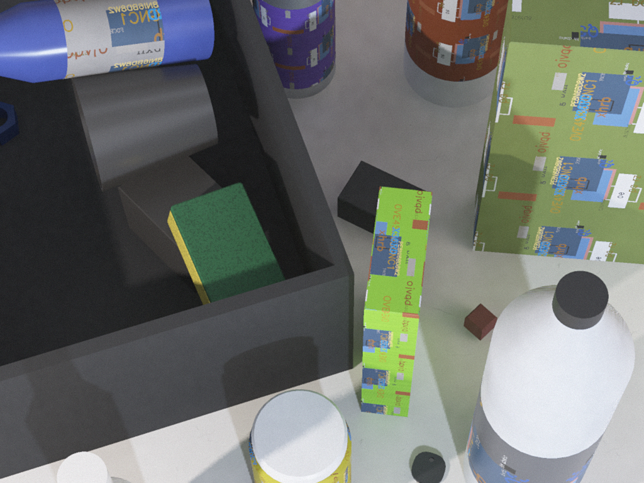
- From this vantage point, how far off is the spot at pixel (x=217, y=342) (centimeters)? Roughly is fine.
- 99 cm
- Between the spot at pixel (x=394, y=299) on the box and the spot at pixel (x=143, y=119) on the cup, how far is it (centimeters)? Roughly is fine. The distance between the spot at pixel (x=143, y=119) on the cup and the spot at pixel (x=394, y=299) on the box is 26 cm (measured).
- 26 cm
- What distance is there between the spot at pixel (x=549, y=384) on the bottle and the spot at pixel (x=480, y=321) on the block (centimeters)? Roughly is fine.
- 28 cm
